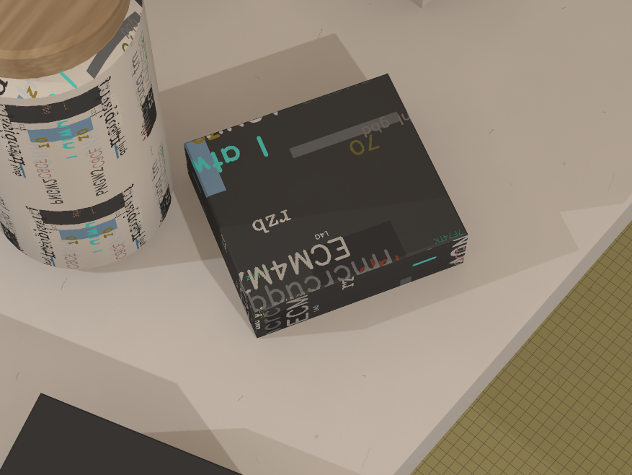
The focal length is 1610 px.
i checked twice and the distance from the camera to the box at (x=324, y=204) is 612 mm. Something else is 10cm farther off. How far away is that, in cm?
71.2cm.
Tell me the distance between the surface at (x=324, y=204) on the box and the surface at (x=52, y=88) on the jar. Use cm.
Around 13.8cm.
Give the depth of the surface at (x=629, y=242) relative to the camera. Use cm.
Around 139.3cm.
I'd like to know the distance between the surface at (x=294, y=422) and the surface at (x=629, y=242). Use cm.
Around 84.4cm.
